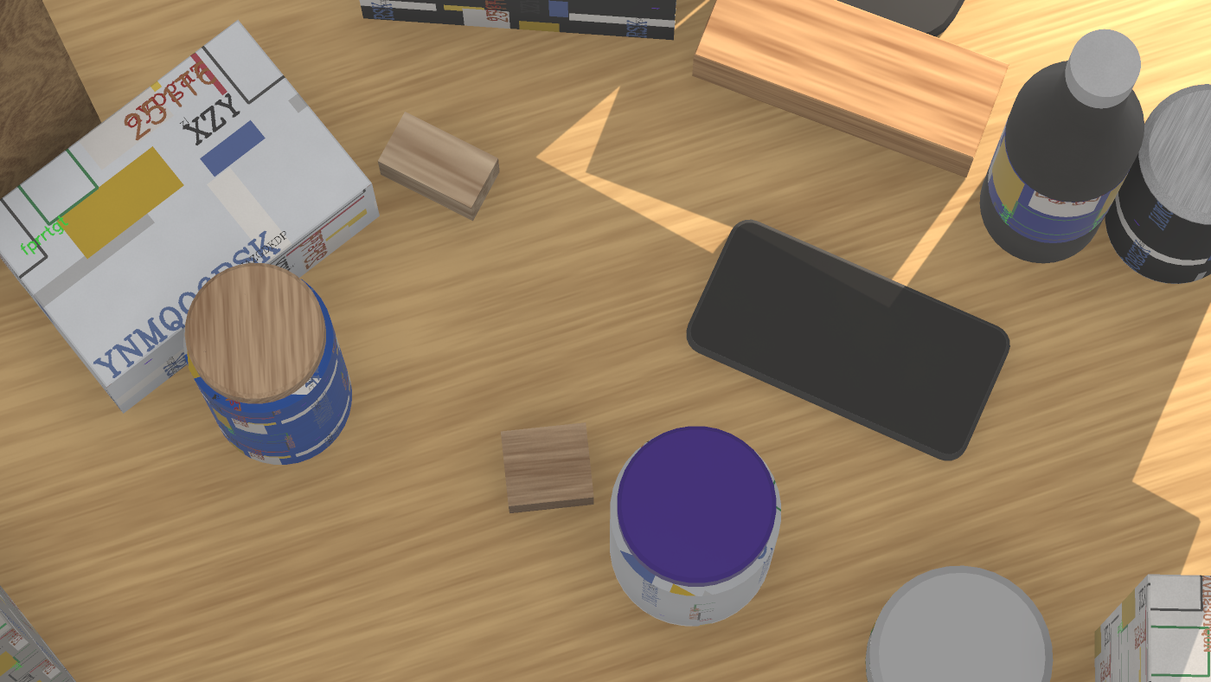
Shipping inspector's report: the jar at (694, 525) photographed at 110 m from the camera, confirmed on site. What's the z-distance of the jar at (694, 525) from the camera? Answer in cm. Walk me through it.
110 m can't be right, so I'll go by the picture.
Physical size: about 7.7 cm
Opposite edges: (610, 525), (779, 525)
Size in pixels = 779 - 610 = 169 px
Focal length: about 3630 px
Depth = focal length * physical size / size in pixels = 3630 * 7.7 / 169 = 165.4 cm
